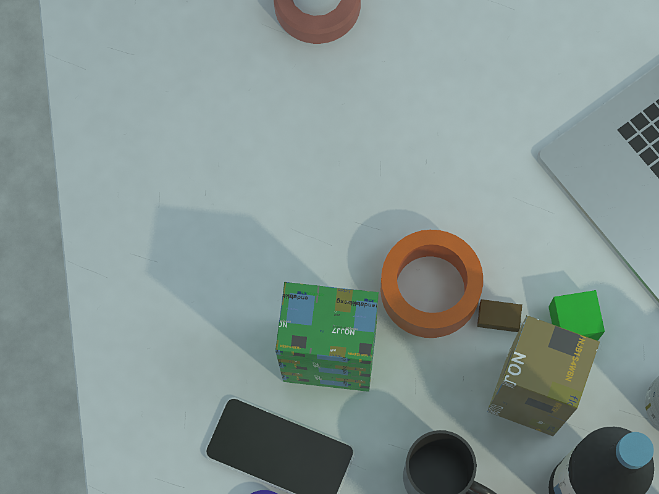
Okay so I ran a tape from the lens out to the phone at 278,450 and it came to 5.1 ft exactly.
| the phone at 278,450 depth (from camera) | 5.1 ft. |
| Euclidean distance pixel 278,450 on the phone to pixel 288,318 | 0.6 ft. |
